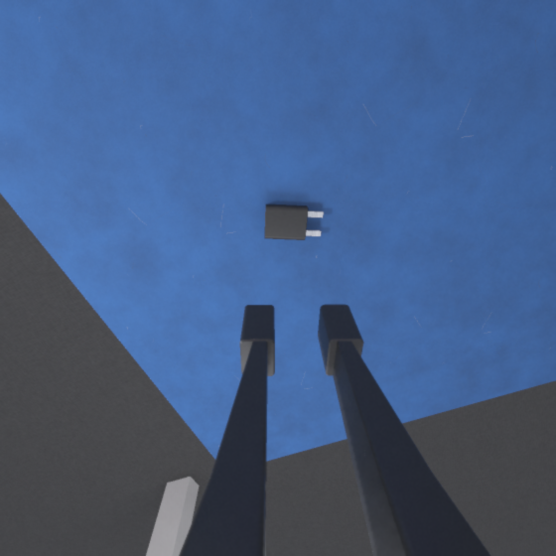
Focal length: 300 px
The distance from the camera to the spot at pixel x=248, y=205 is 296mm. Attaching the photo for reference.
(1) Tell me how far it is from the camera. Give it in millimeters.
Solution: 296mm.
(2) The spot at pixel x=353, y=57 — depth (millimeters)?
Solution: The camera is 245mm from the spot at pixel x=353, y=57.
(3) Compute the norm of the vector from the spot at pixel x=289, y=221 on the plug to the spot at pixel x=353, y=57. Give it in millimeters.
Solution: It comes to 143mm.
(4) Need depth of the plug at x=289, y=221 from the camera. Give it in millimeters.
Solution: The depth is 292mm.
